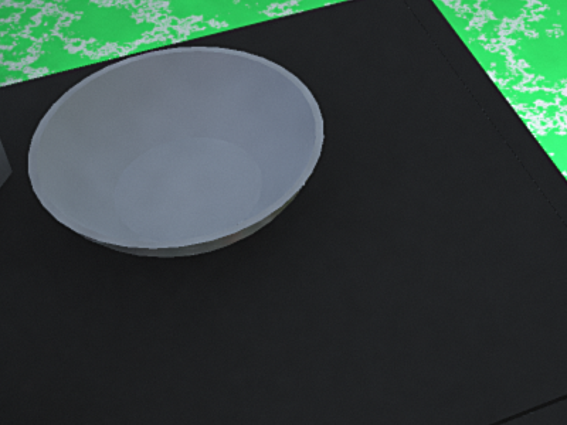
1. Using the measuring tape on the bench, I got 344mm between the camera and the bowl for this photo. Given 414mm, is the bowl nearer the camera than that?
yep
